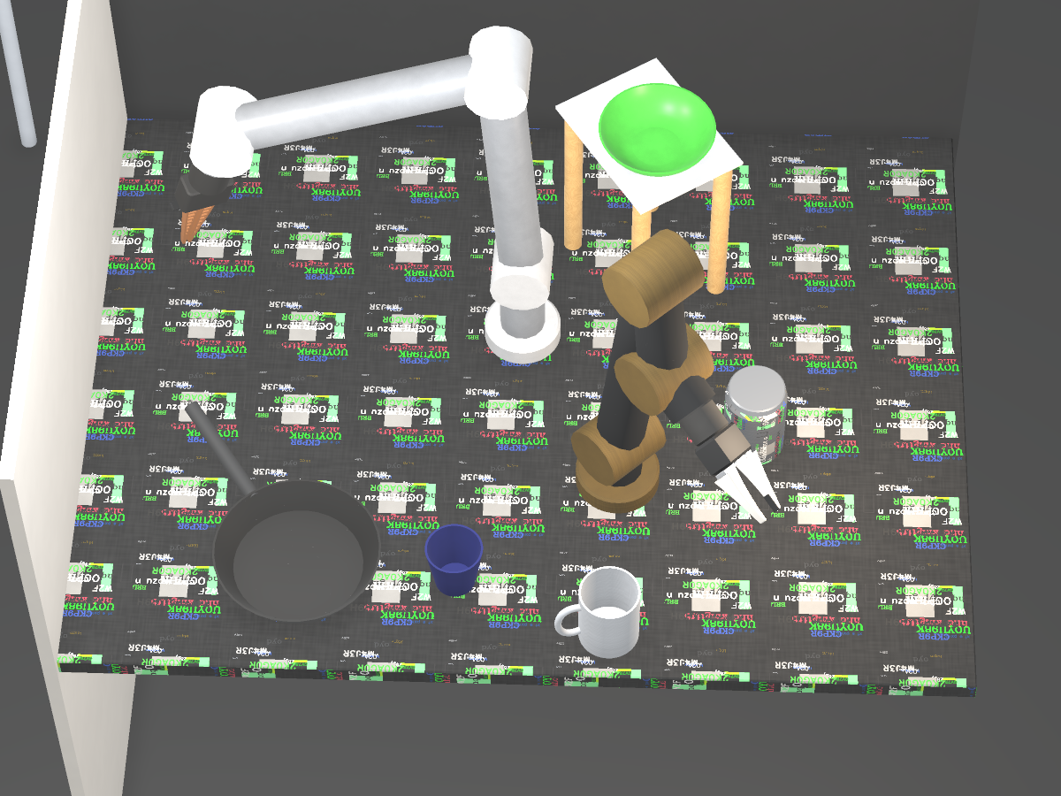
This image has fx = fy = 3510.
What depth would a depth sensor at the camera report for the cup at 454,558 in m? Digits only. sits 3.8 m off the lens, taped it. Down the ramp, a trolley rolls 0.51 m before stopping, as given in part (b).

3.8

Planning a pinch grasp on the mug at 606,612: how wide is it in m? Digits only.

0.08

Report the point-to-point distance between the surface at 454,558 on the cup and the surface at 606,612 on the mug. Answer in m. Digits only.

0.18

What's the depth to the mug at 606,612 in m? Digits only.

3.77

